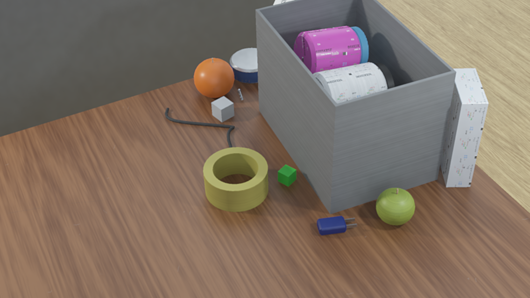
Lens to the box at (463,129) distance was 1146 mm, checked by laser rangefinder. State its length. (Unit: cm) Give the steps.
Depth = 114.6 cm (from the question)
Endpoints: (456, 187), (473, 68)
Size in pixels = √((473 − 456)² + (187 − 68)²) = 120 px
Focal length ≈ 730 px
Real size = depth × size in pixels / focal length = 114.6 × 120 / 730 = 18.8 cm
